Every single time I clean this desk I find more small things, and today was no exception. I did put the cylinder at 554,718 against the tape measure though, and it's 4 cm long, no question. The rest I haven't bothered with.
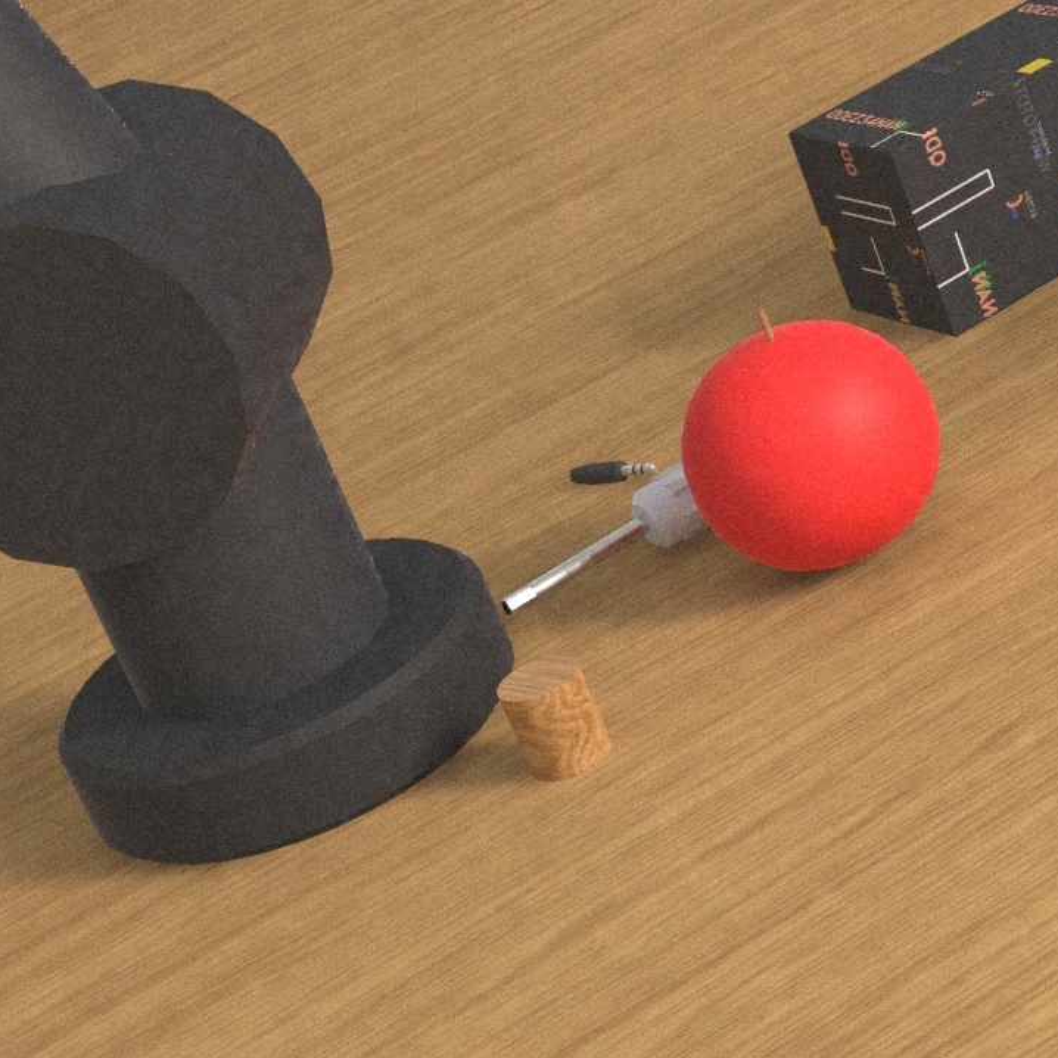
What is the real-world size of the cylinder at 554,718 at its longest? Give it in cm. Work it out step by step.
Real span = 4.0 cm, as given
Answer: 4.0 cm
